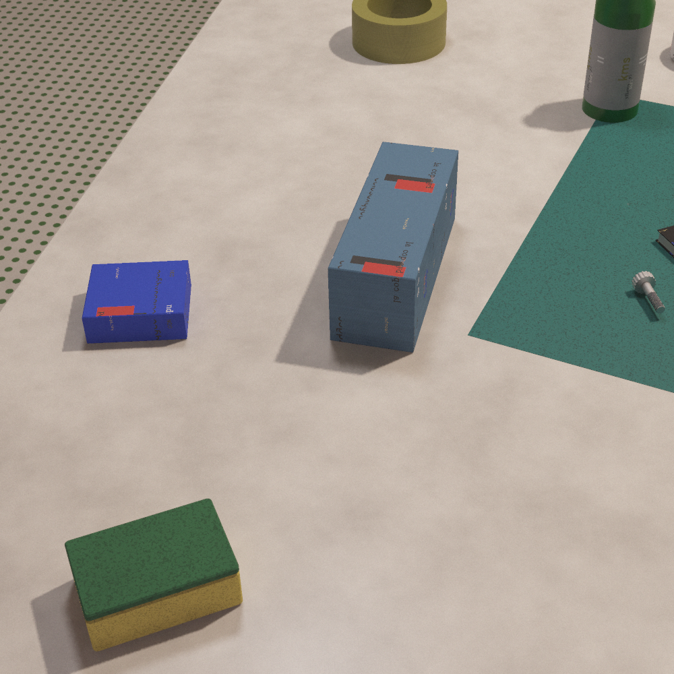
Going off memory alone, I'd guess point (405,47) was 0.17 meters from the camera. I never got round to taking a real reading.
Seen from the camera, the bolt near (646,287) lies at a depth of 0.987 meters.
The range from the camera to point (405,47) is 1.323 meters.
